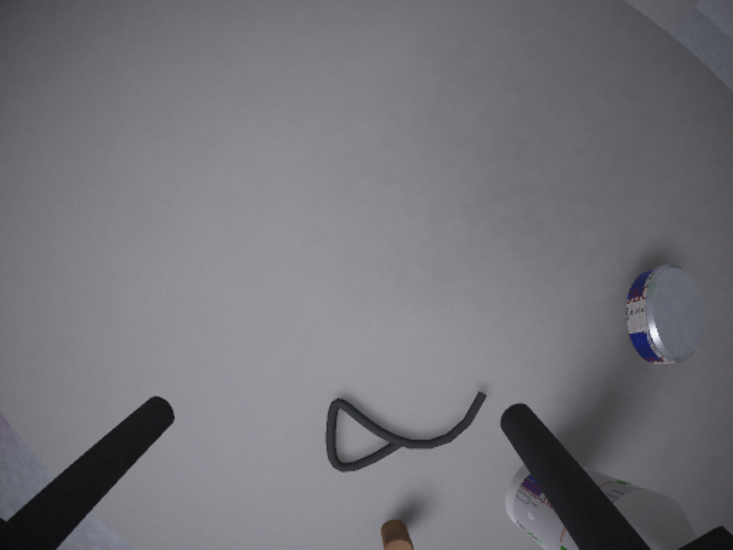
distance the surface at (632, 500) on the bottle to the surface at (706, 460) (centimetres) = 26
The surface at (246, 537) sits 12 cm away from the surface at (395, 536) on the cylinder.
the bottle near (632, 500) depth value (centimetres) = 13
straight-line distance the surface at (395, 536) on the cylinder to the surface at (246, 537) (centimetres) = 12
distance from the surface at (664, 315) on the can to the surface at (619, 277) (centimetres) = 6
